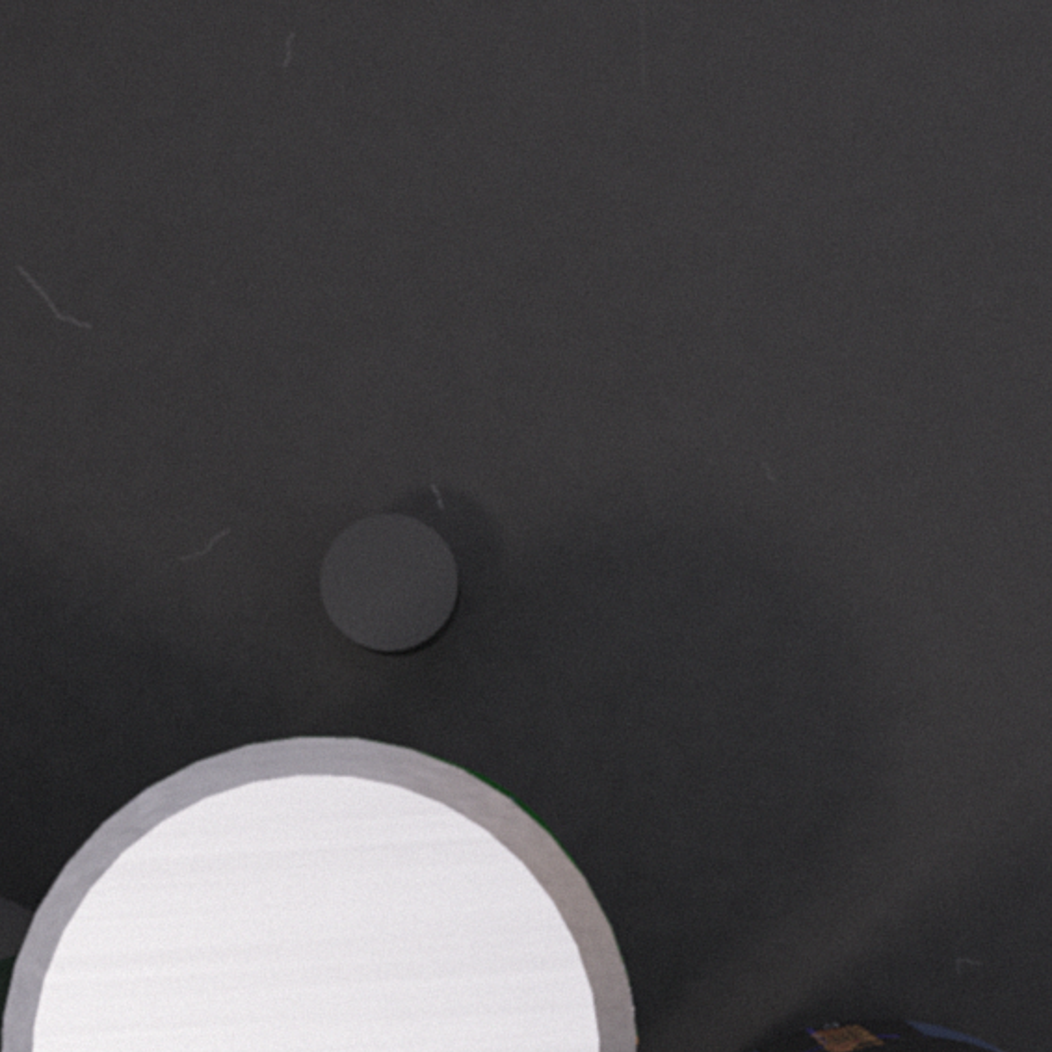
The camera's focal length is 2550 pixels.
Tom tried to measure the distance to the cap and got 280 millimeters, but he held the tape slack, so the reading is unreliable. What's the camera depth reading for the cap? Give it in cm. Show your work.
Actual span ≈ 2.1 cm
Edge pixels: (341, 534), (442, 635)
Apparent span = sqrt((442 - 341)^2 + (635 - 534)^2) = 143 px
Distance = focal length * actual span / apparent span = 2550 * 2.1 / 143 = 37.4 cm
